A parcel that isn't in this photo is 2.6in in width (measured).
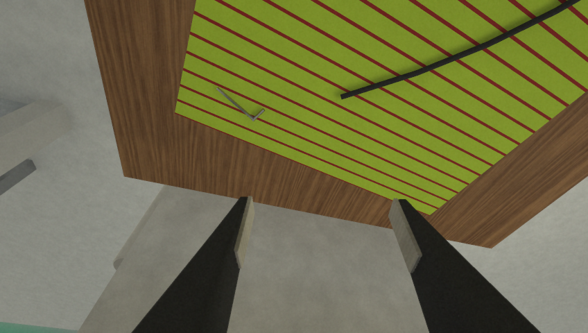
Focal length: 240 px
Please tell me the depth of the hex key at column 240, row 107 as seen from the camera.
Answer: It's about 11in away.
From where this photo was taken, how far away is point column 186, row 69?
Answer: About 10in from the camera.
